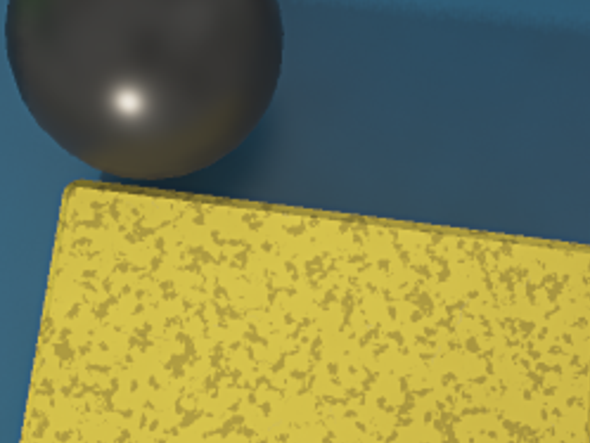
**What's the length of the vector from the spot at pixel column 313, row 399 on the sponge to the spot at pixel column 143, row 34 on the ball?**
6.9 cm

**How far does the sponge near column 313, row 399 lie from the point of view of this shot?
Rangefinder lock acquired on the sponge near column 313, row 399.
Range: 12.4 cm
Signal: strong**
12.4 cm

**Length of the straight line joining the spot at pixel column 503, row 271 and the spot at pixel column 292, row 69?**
7.2 cm

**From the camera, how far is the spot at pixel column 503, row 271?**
13 cm

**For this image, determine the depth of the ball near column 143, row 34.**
10.4 cm

